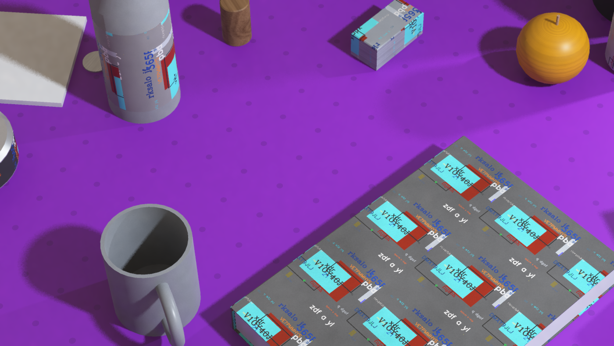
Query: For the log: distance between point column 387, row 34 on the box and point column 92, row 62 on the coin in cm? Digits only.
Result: 26.3
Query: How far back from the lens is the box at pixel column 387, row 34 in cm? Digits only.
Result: 118.7
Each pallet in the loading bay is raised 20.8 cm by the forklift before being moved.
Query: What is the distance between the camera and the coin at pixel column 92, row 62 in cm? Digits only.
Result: 120.6
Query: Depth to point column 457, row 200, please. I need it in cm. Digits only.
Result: 106.5
